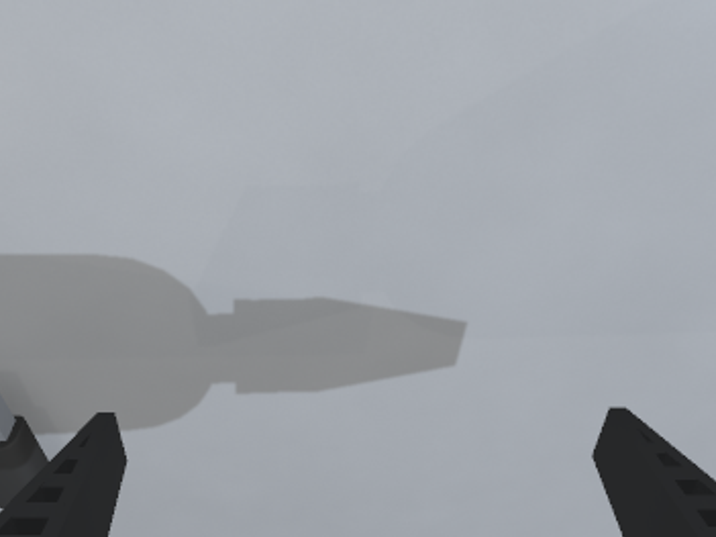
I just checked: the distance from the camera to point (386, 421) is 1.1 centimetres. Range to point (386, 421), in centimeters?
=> 1.1 centimetres can't be right. It looks like about 17.9 centimetres.
